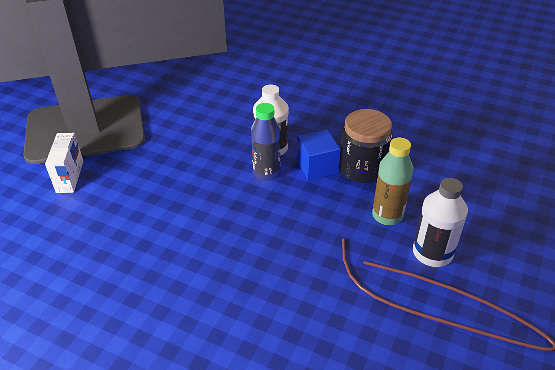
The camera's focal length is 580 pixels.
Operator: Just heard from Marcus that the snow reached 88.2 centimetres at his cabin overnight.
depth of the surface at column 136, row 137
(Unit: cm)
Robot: Approx. 109 centimetres
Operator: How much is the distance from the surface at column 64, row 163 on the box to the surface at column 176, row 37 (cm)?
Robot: Approx. 29.7 centimetres
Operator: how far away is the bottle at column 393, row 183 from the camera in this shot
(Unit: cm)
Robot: Approx. 87.5 centimetres
